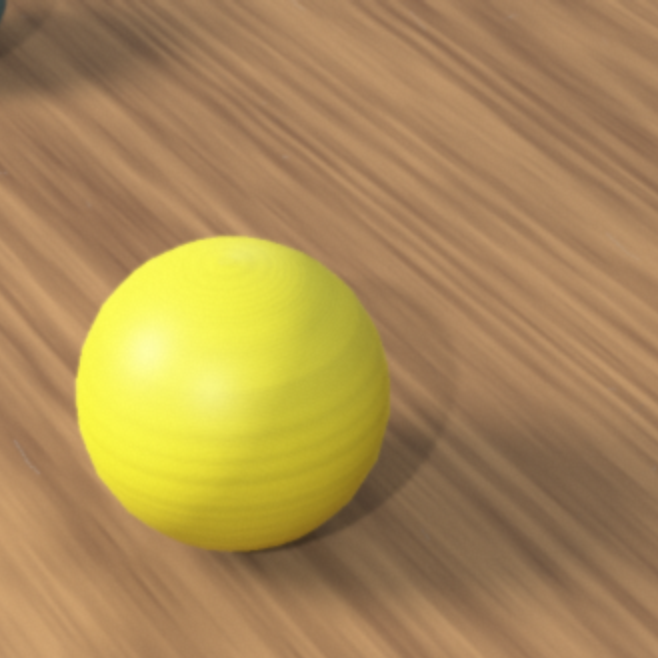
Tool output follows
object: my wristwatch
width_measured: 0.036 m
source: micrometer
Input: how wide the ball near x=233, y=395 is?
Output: 0.065 m wide.
